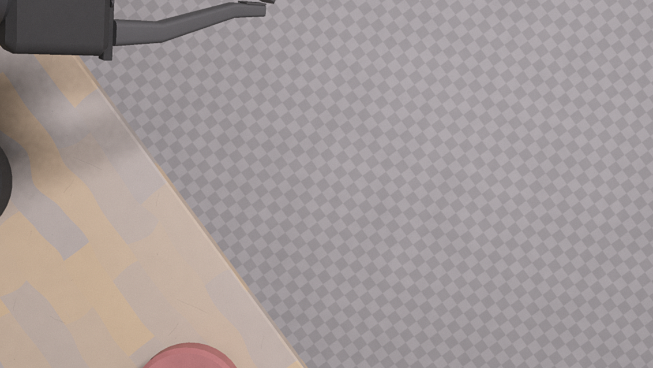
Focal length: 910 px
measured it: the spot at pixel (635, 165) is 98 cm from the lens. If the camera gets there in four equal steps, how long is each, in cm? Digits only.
24.5
